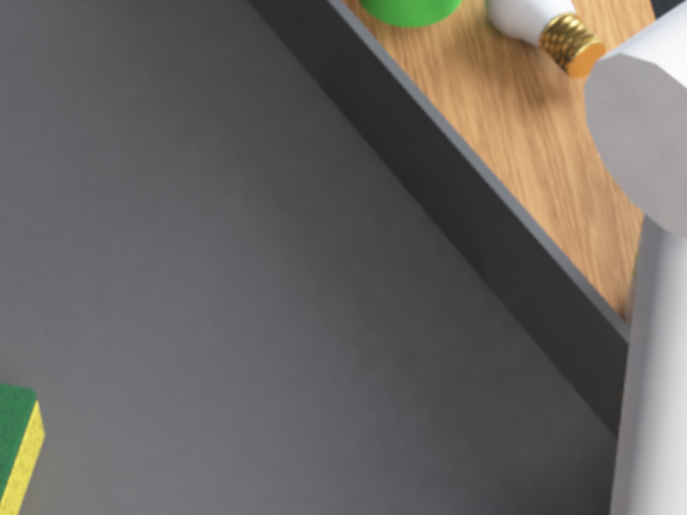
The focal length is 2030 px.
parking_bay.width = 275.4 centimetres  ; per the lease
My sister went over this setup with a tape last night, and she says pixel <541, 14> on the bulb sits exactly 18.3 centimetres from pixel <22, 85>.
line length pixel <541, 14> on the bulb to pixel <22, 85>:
18.3 centimetres
